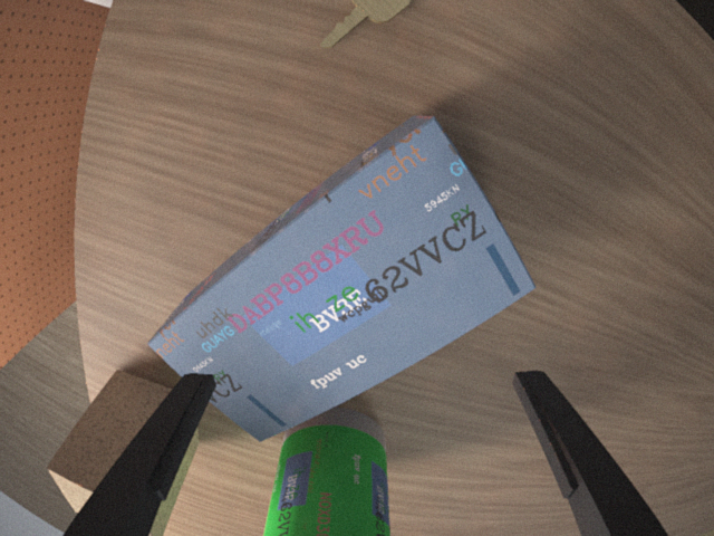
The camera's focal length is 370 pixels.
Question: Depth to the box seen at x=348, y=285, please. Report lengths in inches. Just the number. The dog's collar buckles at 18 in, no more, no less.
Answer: 5

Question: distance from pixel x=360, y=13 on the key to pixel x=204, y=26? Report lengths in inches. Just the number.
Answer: 2.7

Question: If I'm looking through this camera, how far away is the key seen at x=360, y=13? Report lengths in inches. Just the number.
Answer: 4.9

